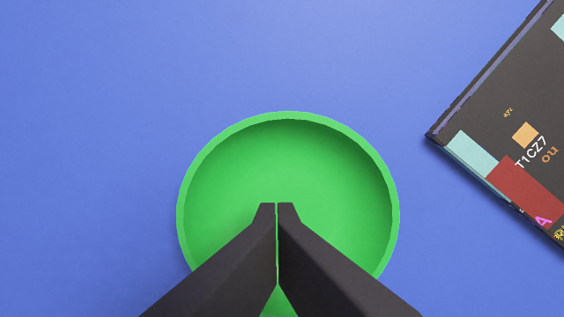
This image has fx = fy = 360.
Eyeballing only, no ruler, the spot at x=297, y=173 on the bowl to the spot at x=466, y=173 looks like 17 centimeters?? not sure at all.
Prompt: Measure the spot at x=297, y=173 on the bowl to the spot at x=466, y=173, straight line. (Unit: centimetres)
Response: Around 8 centimeters.

